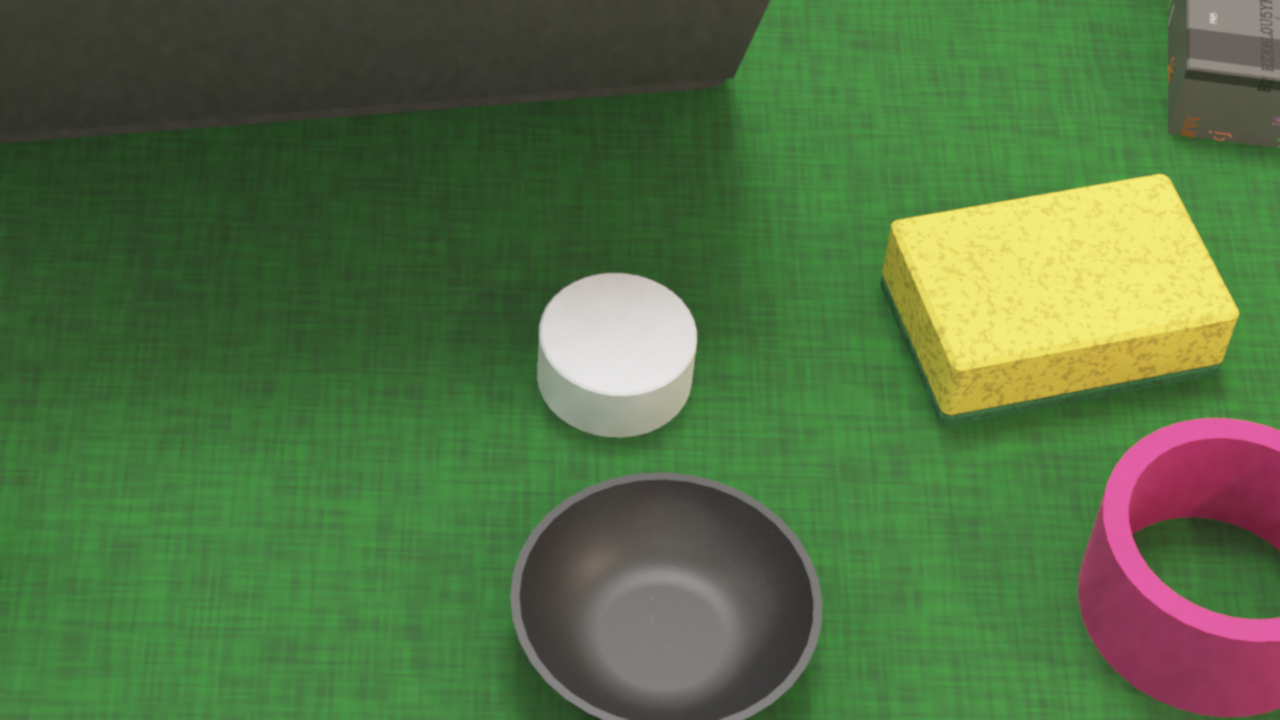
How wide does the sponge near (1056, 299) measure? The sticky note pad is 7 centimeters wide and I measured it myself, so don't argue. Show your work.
Distance ≈ 107.1 cm
Endpoints: (1039, 195), (1078, 400)
Apparent size = sqrt((1078 - 1039)^2 + (400 - 195)^2) = 209 px
Focal length ≈ 2850 px
True size = distance * apparent size / focal length = 107.1 * 209 / 2850 = 7.9 cm
